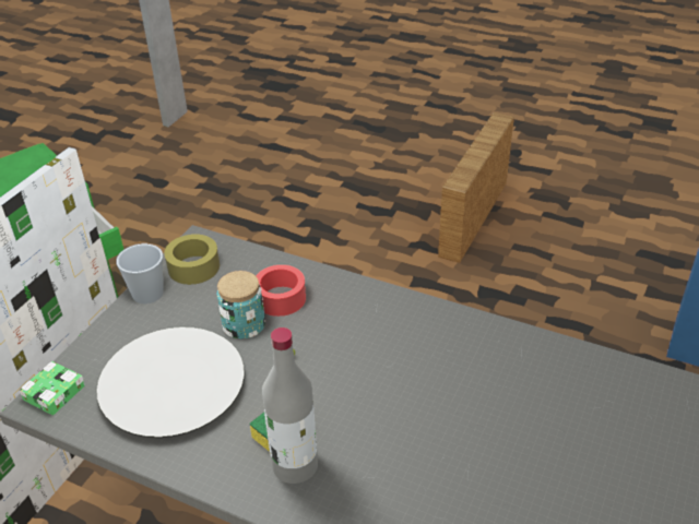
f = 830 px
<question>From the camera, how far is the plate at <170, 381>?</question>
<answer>roughly 1.51 m</answer>
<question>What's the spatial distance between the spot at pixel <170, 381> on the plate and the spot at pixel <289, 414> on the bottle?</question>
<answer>roughly 0.37 m</answer>
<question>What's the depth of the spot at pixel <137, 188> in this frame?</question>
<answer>roughly 3.3 m</answer>
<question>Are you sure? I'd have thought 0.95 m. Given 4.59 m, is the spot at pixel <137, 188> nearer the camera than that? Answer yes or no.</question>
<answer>yes</answer>
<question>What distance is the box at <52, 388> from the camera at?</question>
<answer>roughly 1.47 m</answer>
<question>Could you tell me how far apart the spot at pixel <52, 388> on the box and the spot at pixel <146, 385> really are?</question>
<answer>roughly 0.16 m</answer>
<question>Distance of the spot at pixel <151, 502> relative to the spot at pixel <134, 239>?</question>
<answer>roughly 1.16 m</answer>
